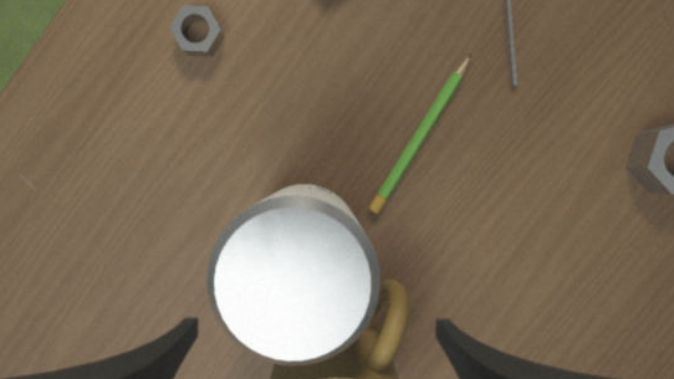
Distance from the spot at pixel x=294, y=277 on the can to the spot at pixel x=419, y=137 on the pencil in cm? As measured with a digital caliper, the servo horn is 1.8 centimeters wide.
14.7 centimeters
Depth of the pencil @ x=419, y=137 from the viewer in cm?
28.5 centimeters
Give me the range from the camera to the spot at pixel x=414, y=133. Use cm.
29.2 centimeters
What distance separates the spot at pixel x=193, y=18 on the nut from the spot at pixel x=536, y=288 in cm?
27.2 centimeters
